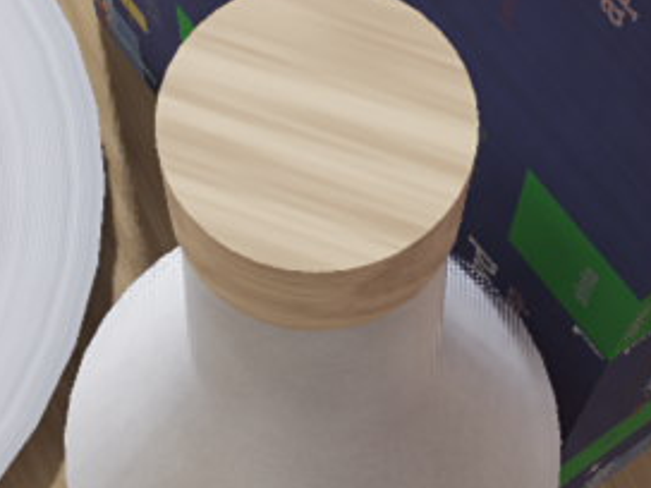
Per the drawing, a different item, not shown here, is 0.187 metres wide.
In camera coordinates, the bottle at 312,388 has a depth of 0.192 metres.
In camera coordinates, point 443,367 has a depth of 0.223 metres.
